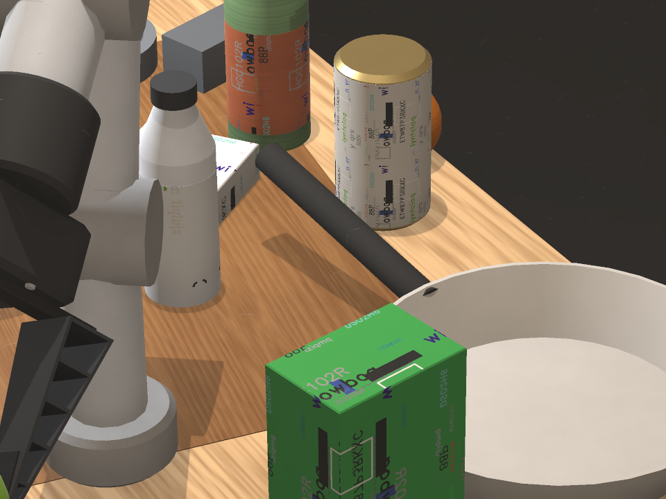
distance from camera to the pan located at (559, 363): 6 feet.
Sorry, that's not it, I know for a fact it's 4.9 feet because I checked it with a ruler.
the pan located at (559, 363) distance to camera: 4.9 feet.
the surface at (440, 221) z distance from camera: 5.3 feet.
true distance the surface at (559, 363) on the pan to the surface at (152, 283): 0.8 feet.
